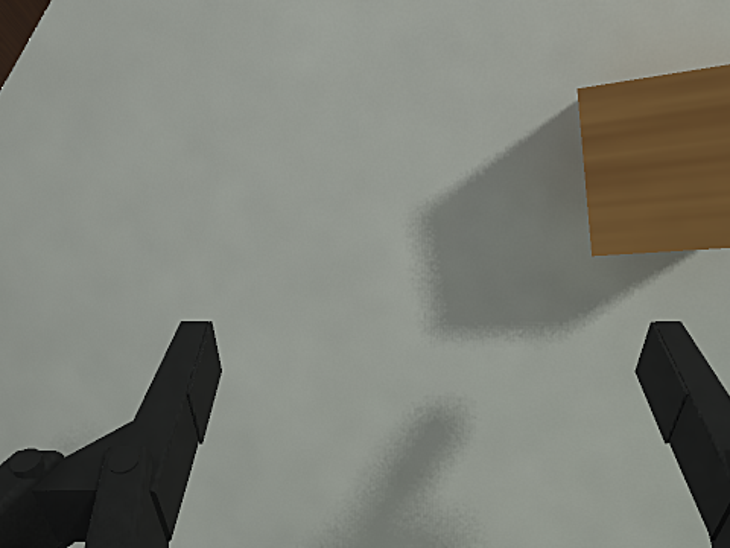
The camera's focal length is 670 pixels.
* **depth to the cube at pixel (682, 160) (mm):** 134
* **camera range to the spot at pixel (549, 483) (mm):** 205
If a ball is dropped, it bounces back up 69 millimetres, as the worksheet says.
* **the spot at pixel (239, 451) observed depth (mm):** 255
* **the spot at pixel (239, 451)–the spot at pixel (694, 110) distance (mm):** 195
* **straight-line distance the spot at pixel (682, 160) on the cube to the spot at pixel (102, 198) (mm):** 199
